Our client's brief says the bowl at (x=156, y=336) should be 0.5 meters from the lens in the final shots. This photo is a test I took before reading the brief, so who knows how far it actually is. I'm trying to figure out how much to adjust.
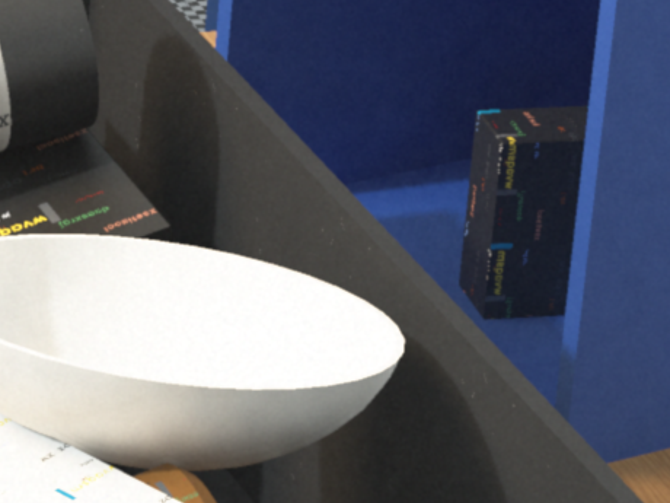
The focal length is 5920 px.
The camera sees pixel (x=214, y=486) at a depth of 2.5 meters.
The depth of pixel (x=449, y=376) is 2.3 meters.
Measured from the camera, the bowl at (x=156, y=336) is 2.4 meters away.
